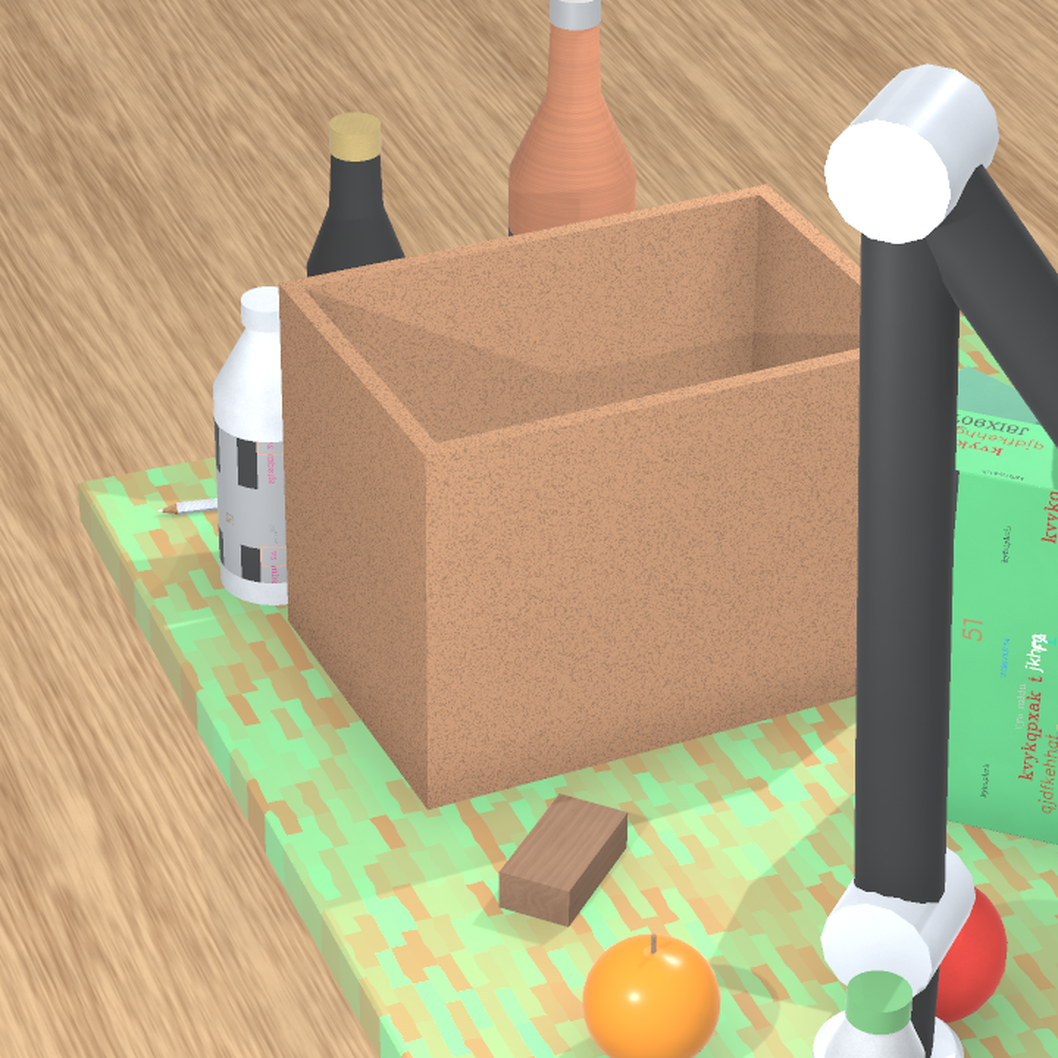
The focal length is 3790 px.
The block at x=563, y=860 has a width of 0.04 m.
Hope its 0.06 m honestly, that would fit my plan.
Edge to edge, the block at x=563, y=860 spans 0.04 m.
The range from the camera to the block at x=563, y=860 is 1.95 m.
